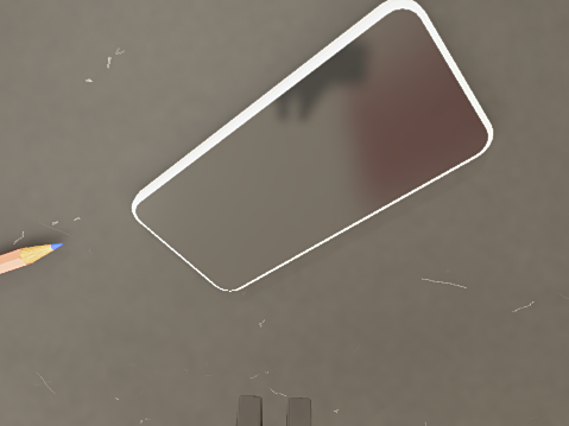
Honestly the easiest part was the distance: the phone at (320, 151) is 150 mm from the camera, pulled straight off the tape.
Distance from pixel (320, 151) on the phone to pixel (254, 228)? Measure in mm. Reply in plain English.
Straight line: 41 mm.
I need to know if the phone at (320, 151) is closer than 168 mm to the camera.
yes
